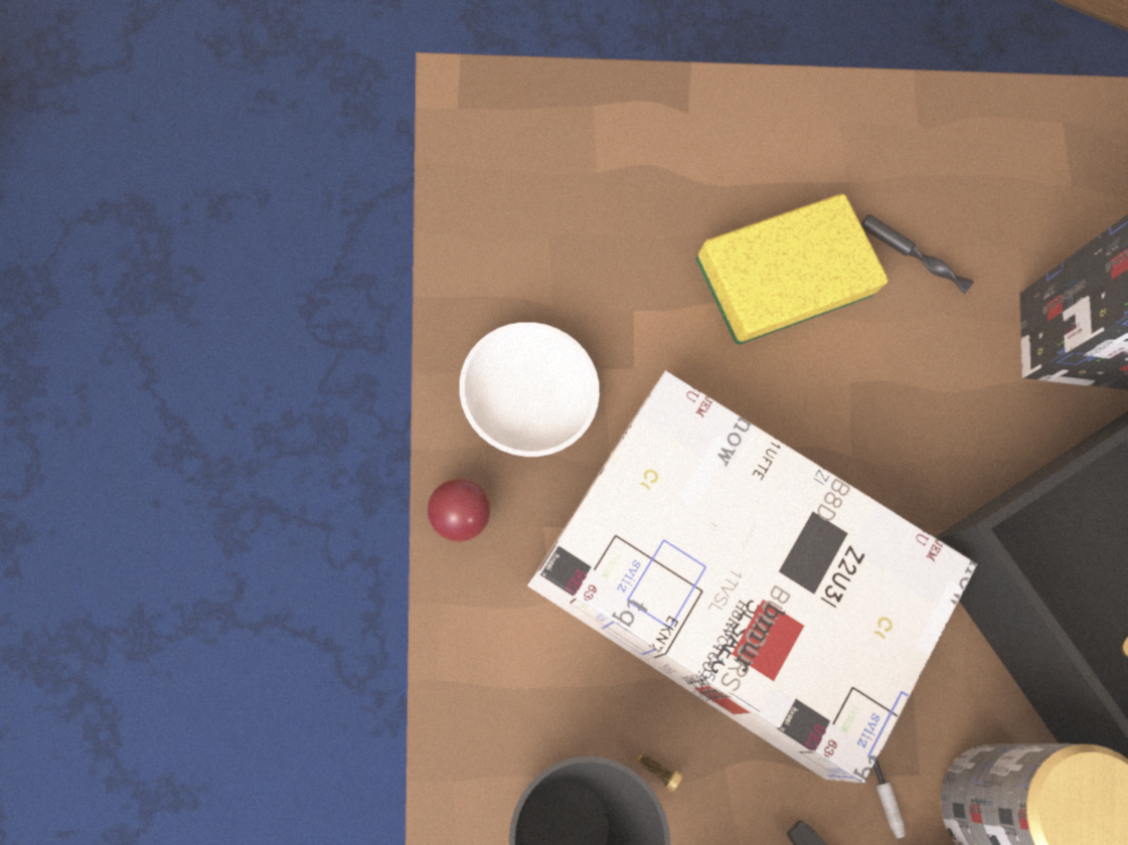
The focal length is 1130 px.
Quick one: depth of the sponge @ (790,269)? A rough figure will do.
0.76 m
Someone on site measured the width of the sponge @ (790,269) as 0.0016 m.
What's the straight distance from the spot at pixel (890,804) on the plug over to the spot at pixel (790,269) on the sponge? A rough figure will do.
0.35 m
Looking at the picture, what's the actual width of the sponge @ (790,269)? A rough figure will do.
0.0016 m can't be right. It looks like about 0.07 m.
